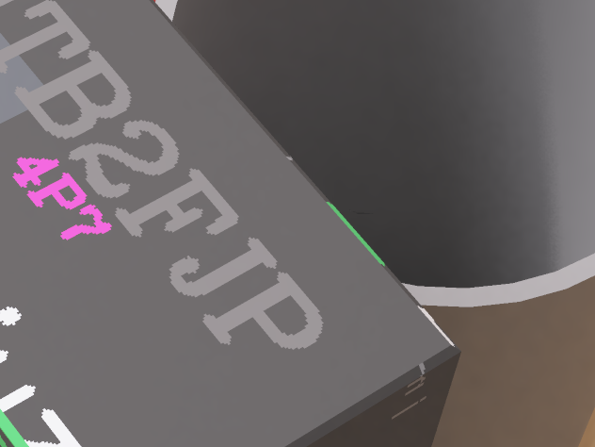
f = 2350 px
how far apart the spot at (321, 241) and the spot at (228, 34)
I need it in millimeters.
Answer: 144
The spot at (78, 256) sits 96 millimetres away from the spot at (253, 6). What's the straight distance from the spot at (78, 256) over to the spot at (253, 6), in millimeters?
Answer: 96
